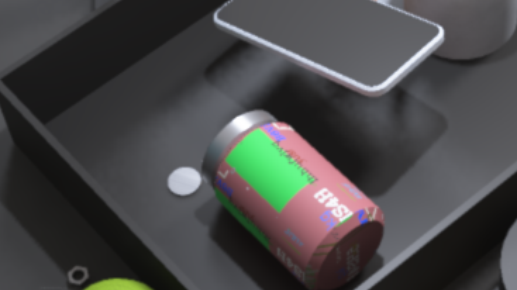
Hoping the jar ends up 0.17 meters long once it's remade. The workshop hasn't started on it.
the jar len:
0.13 meters
